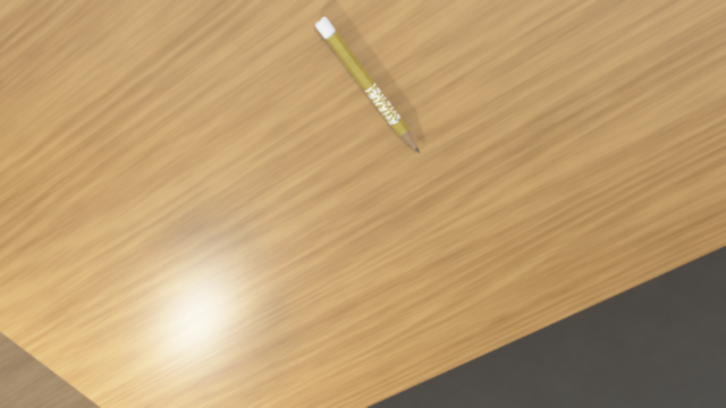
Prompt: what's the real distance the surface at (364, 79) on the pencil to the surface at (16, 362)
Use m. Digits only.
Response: 1.906

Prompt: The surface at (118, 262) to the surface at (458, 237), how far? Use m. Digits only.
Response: 0.322

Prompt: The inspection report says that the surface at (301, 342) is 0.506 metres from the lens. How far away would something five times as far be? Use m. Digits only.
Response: 2.53

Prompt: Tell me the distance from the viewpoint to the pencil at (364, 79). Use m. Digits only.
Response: 0.367

